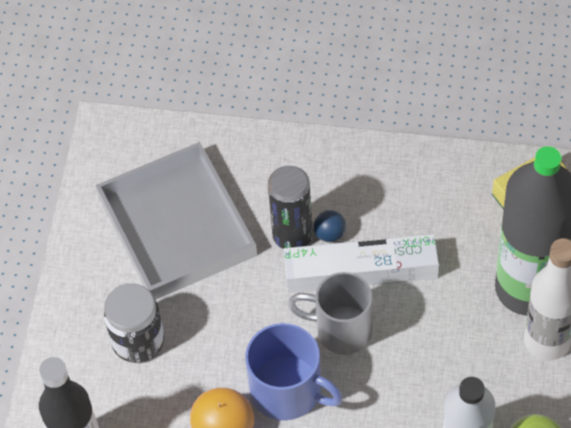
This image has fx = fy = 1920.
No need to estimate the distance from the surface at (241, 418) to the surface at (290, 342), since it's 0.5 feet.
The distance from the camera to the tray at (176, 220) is 10 feet.
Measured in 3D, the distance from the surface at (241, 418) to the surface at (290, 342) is 0.5 feet.
